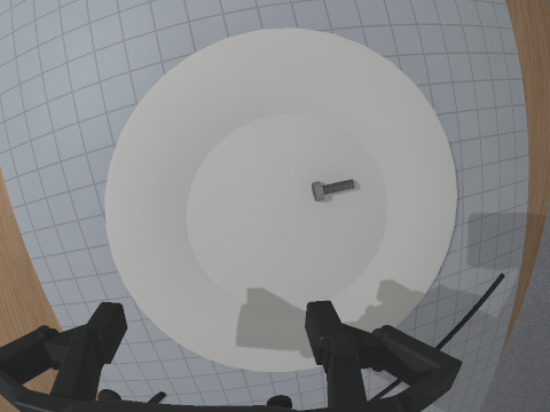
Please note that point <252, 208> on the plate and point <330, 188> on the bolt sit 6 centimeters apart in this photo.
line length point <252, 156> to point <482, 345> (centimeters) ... 37
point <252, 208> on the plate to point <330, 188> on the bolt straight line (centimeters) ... 6
